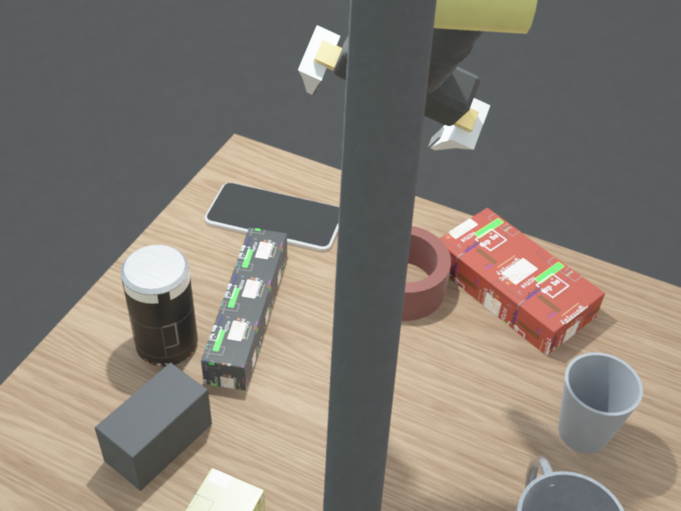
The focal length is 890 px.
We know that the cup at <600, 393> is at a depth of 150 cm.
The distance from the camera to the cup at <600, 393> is 150 cm.
